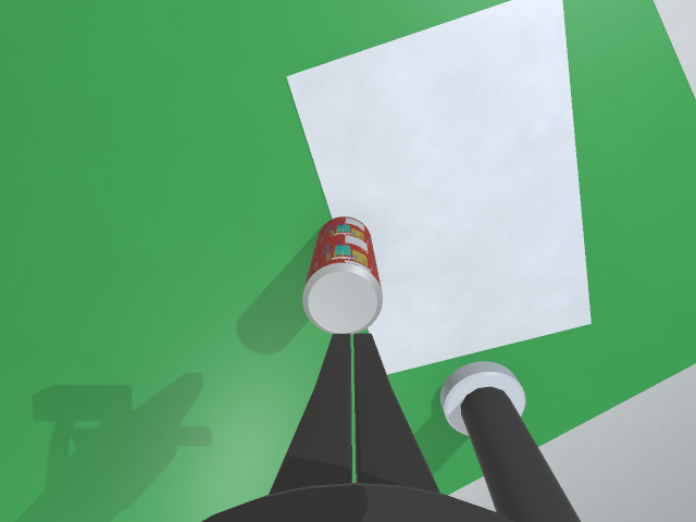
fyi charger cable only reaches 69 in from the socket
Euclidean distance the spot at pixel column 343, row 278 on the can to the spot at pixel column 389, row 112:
6.8 in
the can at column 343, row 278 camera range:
9.4 in
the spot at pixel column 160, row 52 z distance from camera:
12.4 in
